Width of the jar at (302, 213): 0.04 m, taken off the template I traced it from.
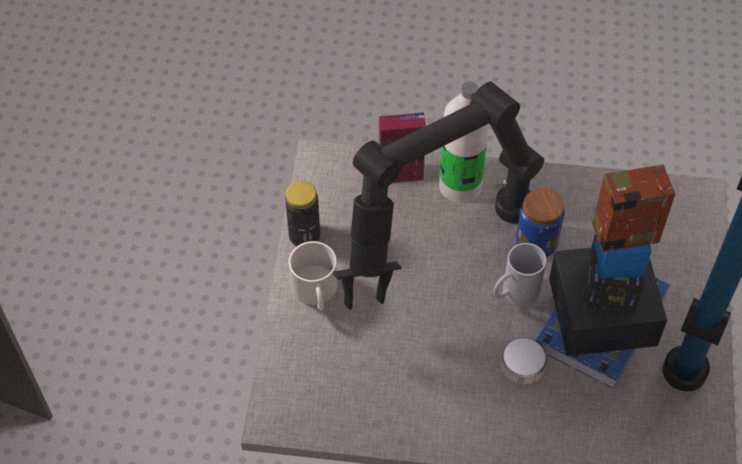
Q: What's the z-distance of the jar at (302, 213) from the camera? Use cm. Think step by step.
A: Real size ≈ 4.0 cm (from the question)
Endpoints: (287, 214), (318, 211)
Apparent size = √((318 − 287)² + (214 − 211)²) = 31 px
Focal length ≈ 1300 px
Distance = focal length × real size / apparent size = 1300 × 4.0 / 31 = 167.7 cm
